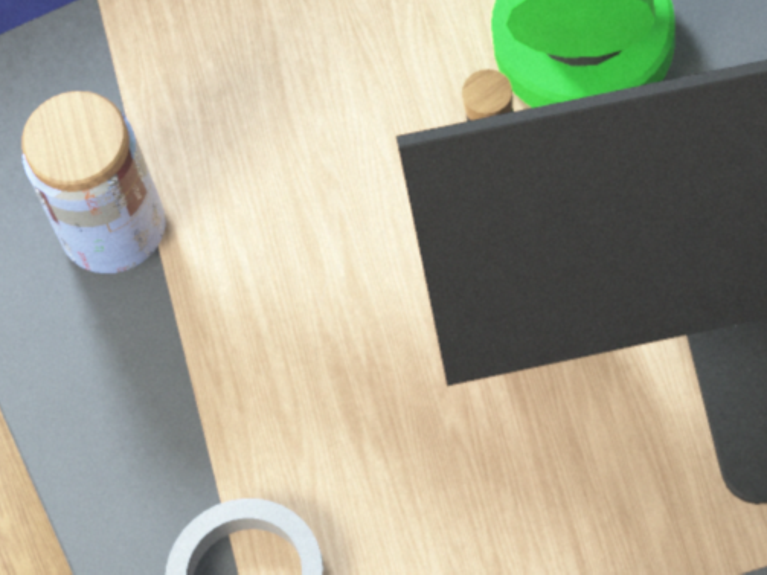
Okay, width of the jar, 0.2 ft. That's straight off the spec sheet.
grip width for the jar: 0.2 ft.
